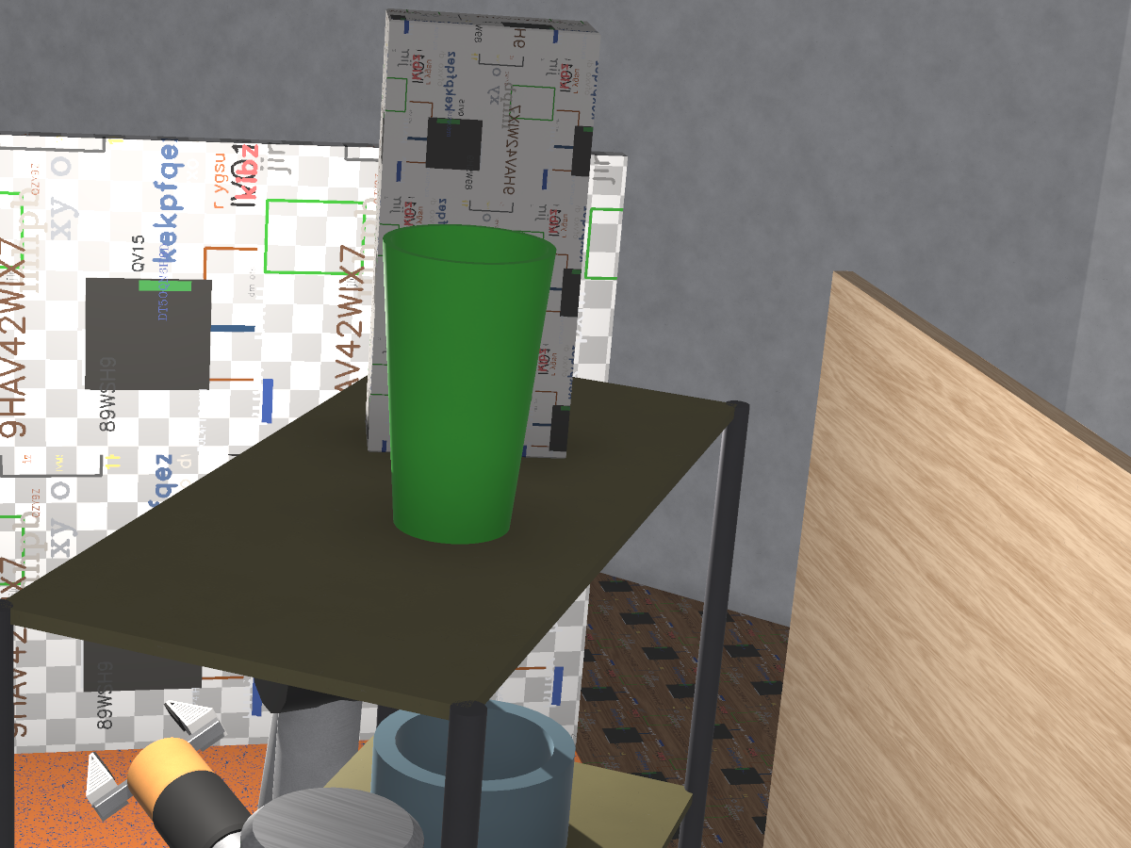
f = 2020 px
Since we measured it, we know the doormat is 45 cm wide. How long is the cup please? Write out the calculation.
Distance ≈ 78.0 cm
Edge pixels: (469, 225), (469, 543)
Size in pixels = 543 − 225 = 318 px
True size = distance × size in pixels ÷ focal length = 78.0 × 318 ÷ 2020 = 12.3 cm
